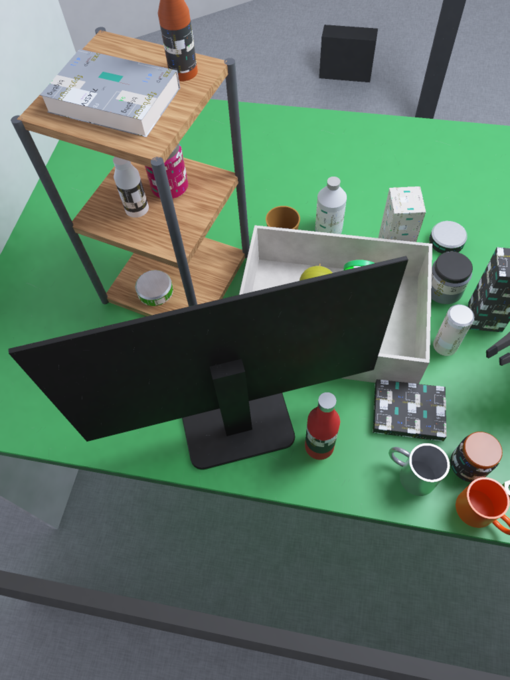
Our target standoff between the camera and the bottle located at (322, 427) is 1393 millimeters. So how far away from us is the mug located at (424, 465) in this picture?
The mug located at (424, 465) sits about 1126 millimeters away.
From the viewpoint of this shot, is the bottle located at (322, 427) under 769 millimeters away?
no
